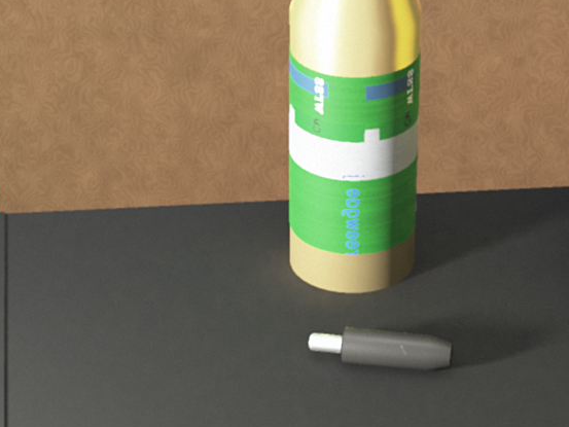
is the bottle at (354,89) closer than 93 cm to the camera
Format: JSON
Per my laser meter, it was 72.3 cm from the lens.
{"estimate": true}
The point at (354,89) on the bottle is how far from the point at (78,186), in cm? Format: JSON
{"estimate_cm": 86.1}
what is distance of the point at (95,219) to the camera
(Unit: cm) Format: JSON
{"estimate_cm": 79.6}
